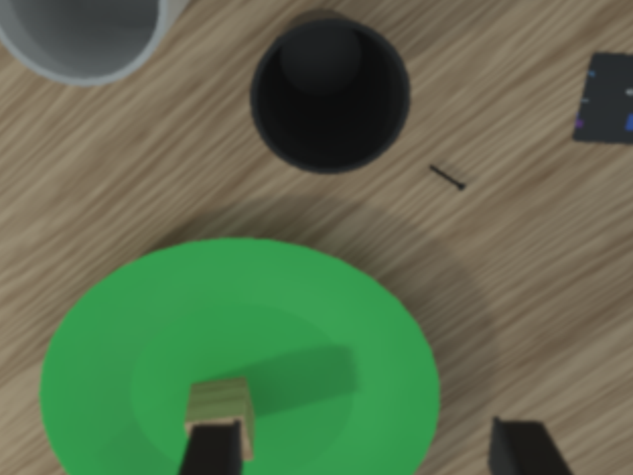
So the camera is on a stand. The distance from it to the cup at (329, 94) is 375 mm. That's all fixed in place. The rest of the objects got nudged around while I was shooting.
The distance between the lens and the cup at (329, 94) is 375 mm.
